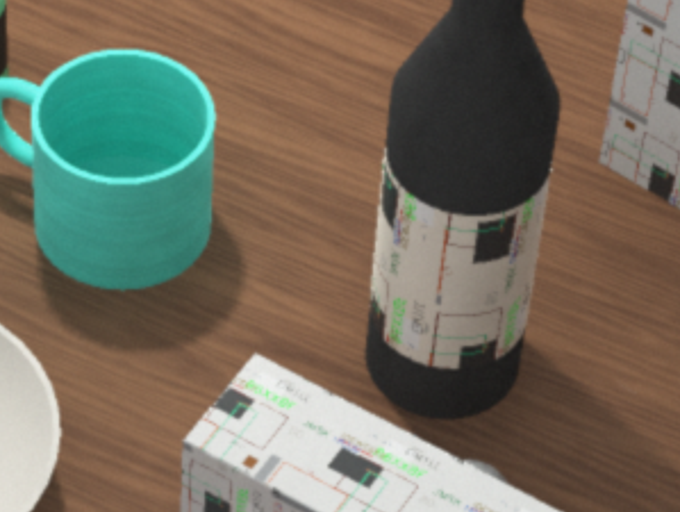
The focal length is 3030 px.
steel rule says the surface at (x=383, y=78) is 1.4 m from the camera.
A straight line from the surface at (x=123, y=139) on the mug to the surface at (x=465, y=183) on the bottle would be 0.24 m long.
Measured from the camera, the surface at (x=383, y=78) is 1.4 m away.
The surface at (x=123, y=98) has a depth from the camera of 1.33 m.
